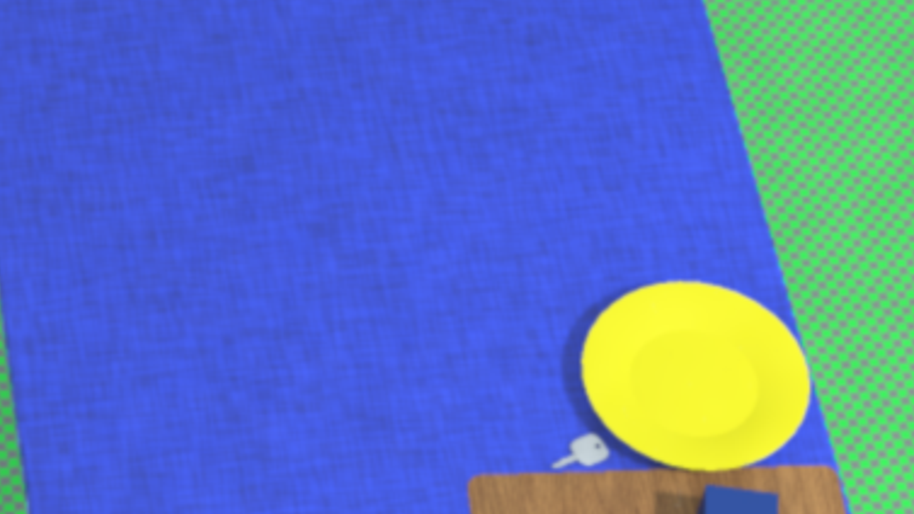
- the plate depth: 2.7 m
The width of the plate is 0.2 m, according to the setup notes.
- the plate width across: 0.2 m
